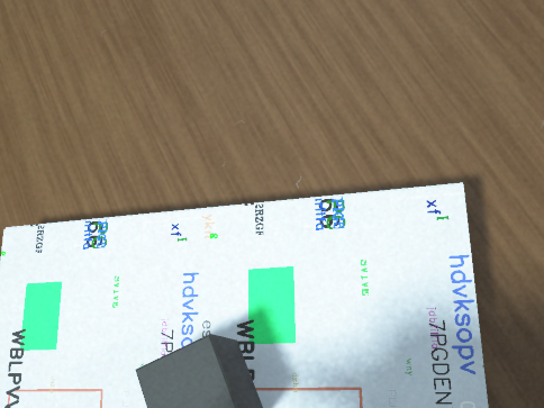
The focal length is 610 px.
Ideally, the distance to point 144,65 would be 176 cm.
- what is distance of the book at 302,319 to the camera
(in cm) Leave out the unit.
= 20
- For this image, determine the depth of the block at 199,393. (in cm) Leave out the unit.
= 18
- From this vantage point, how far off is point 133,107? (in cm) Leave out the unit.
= 26
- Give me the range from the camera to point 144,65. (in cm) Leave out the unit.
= 27
